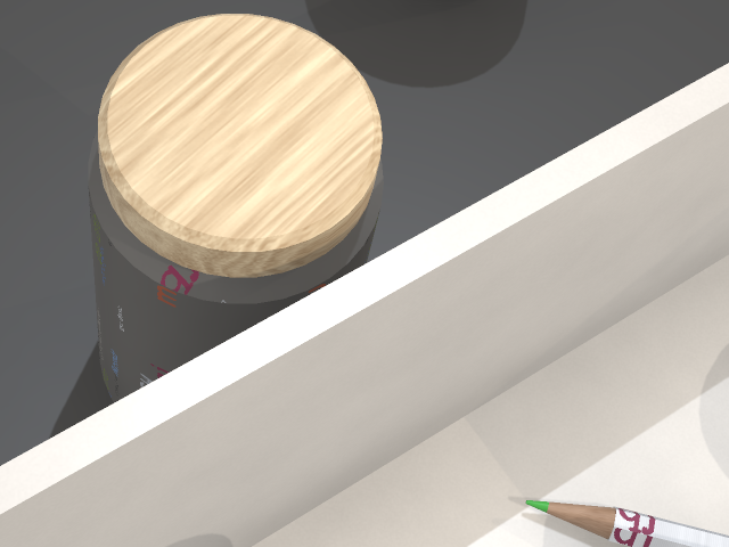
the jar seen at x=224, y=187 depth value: 12.8 inches
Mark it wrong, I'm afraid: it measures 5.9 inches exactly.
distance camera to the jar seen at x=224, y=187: 5.9 inches
